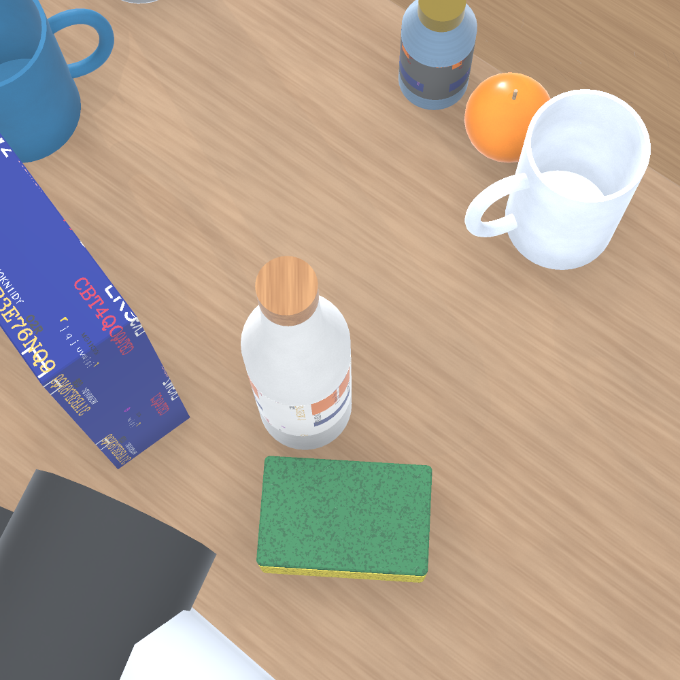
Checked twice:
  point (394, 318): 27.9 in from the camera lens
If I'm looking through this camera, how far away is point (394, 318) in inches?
27.9
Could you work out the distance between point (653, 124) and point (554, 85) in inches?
4.5
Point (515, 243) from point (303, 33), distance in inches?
7.1
